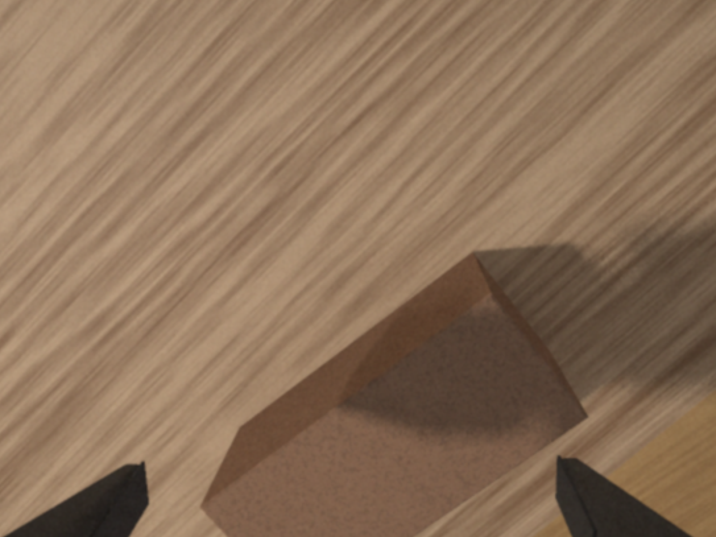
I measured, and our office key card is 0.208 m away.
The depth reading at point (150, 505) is 0.296 m.
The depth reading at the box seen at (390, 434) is 0.218 m.
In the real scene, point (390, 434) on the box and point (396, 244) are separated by 0.076 m, point to point.
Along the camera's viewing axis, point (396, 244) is 0.265 m out.
